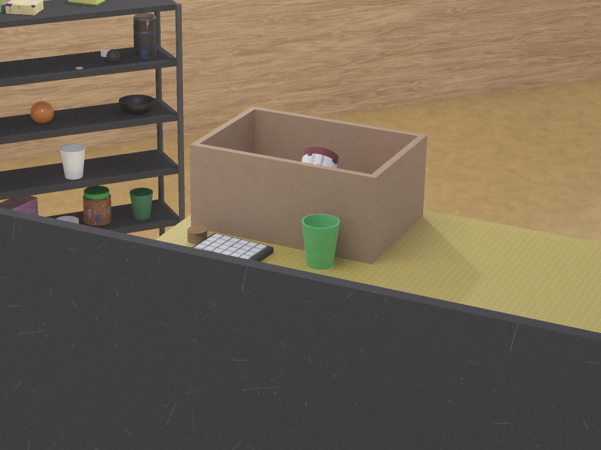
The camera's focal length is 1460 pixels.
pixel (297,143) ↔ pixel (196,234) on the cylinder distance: 33 cm
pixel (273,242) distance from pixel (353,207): 19 cm
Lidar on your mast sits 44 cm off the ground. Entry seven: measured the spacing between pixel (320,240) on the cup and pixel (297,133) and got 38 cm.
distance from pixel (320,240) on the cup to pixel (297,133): 38 cm
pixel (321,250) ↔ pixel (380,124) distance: 326 cm
